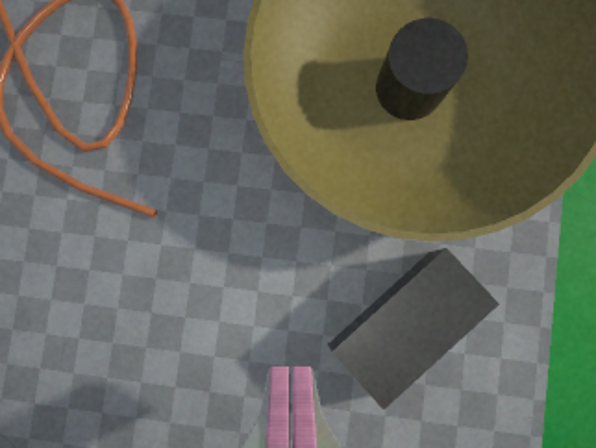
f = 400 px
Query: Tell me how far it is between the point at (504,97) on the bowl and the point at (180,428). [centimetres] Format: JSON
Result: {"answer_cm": 21.2}
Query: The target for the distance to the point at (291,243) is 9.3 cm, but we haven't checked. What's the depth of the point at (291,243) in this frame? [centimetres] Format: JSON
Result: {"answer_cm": 18.7}
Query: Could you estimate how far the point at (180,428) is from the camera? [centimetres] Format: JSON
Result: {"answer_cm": 17.3}
